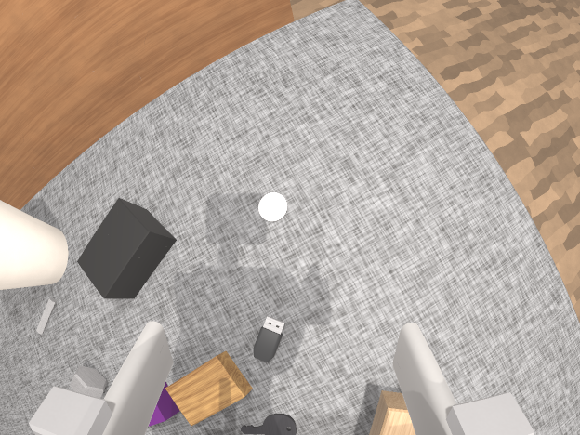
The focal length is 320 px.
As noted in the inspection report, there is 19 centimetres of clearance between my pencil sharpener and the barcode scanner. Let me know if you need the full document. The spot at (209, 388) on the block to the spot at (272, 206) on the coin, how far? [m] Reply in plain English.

The distance is about 0.148 meters.

